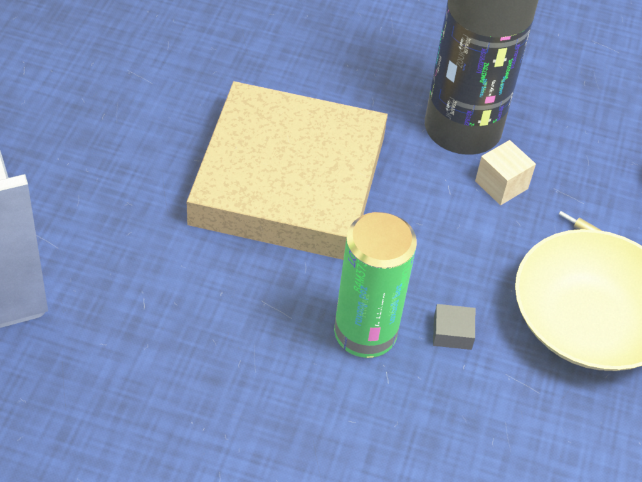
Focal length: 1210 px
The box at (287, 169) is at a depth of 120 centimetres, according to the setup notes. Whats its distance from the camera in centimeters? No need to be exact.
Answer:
120 centimetres.
